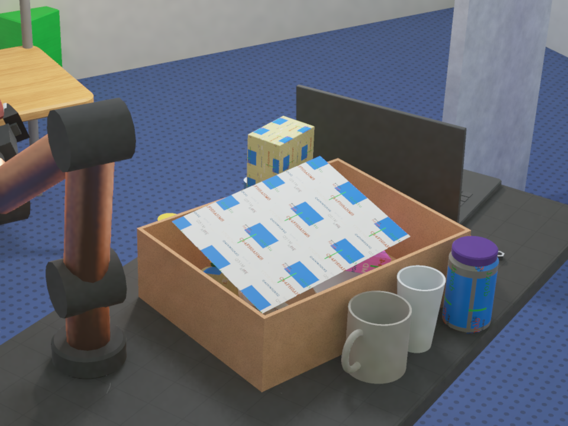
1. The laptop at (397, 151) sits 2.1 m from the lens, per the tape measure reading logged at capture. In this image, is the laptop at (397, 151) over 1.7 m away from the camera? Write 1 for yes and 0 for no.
1
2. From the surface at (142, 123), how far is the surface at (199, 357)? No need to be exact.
2.4 m
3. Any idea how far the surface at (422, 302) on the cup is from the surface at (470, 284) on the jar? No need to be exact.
0.1 m
